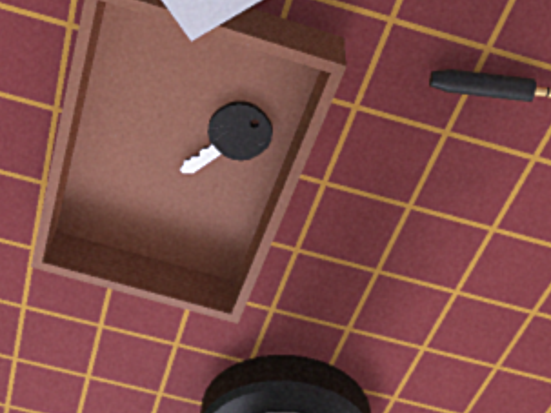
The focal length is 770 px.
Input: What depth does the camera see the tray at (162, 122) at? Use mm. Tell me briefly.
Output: 312mm, roughly.
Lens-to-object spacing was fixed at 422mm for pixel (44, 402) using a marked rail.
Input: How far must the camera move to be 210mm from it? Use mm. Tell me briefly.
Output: It works out to 212mm.
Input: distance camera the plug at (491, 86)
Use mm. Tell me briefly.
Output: 291mm.
